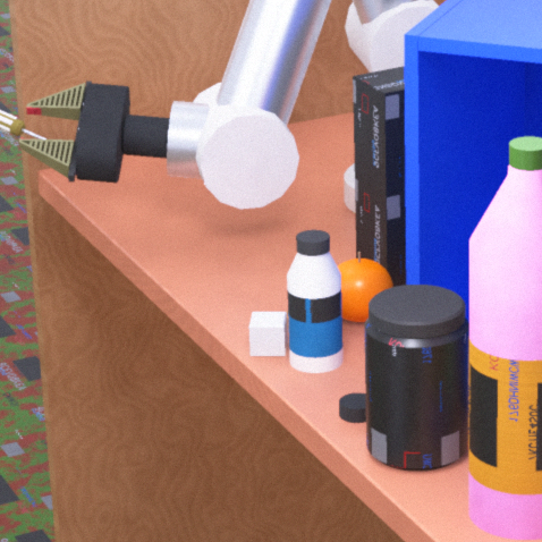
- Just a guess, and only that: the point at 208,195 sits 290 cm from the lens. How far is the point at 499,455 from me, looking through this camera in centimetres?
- 166 cm
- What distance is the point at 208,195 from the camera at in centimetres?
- 238 cm
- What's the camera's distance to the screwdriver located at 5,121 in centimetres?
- 221 cm
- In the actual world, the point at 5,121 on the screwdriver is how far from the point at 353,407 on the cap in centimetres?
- 55 cm
